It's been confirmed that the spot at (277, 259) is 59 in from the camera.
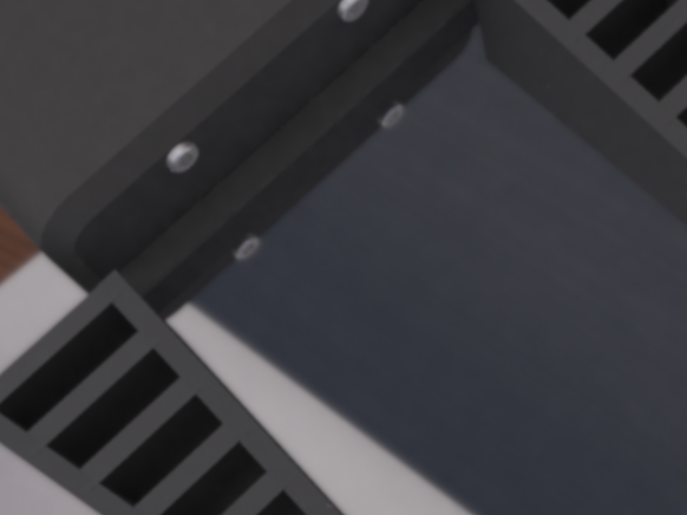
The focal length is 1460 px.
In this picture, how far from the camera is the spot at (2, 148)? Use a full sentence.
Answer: The camera depth at the spot at (2, 148) is 10.4 in.
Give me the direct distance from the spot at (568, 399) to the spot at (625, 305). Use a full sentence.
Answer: The distance from the spot at (568, 399) to the spot at (625, 305) is 6.1 in.
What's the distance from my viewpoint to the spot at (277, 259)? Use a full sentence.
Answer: The camera is separated from the spot at (277, 259) by 59 in.
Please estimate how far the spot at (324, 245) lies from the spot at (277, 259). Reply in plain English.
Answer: Straight-line distance, the spot at (324, 245) to the spot at (277, 259): 3.8 in.
